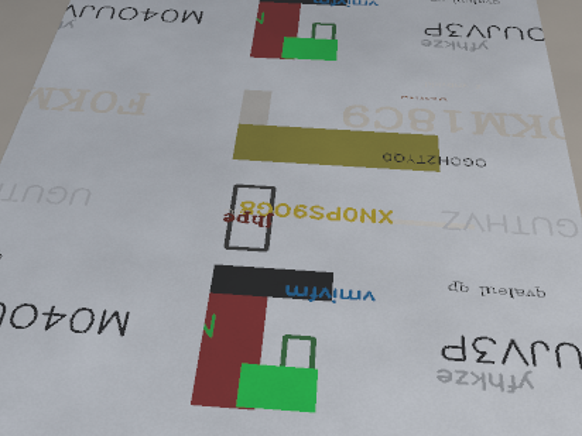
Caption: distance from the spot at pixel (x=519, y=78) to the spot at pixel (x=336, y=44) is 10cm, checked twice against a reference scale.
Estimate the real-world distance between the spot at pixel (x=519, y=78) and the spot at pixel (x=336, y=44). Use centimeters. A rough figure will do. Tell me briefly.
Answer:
As the crow flies, the spot at pixel (x=519, y=78) to the spot at pixel (x=336, y=44) is 10cm.
